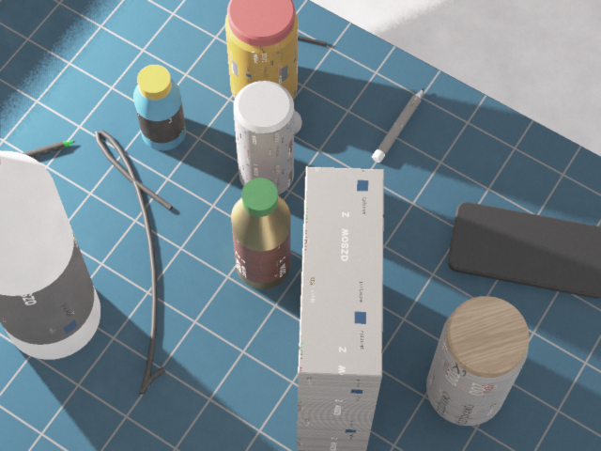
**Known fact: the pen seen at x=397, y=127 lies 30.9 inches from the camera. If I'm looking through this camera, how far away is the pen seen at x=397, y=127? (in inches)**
30.9 inches.

